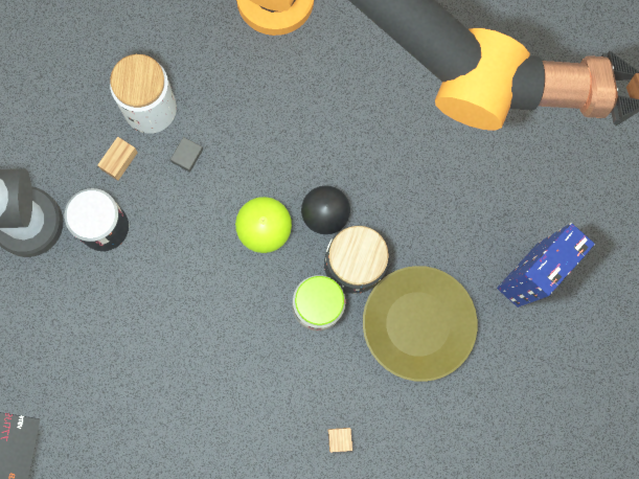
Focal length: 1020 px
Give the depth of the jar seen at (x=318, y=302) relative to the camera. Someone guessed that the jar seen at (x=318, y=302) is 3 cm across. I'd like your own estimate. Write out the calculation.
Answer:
Actual span ≈ 7.0 cm
Edge pixels: (293, 303), (344, 303)
Span in pixels = 344 - 293 = 51 px
Distance from the camera = focal length × actual span / span in pixels = 1020 × 7.0 / 51 = 140.0 cm
